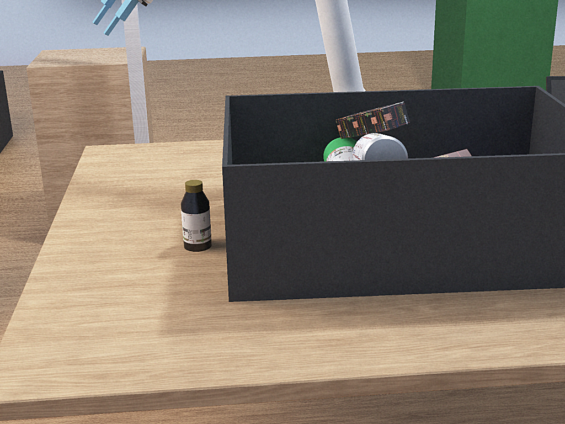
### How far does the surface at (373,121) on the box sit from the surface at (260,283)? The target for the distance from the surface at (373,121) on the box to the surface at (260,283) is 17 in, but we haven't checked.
13.7 in.

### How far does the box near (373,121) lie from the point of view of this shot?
53.3 in.

